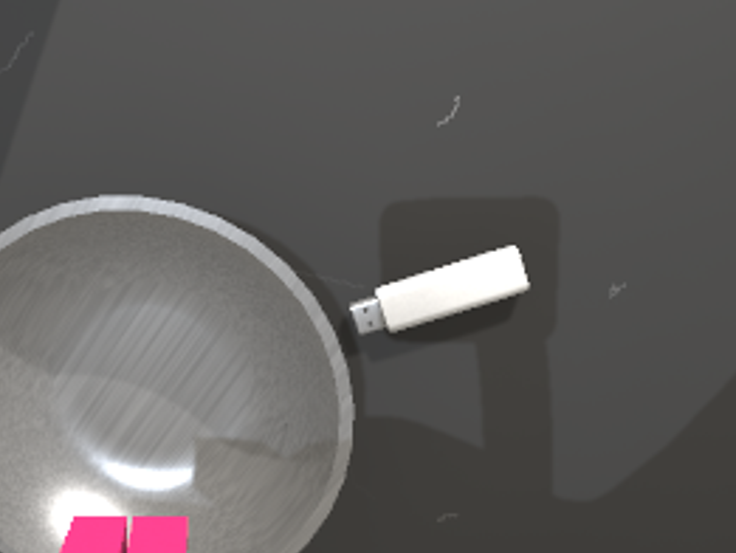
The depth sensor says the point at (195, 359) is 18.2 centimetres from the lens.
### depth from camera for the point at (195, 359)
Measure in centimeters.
18.2 centimetres

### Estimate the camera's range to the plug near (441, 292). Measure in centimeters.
18.3 centimetres

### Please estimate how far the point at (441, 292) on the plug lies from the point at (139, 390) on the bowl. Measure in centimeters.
8 centimetres

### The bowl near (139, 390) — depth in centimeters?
18.2 centimetres

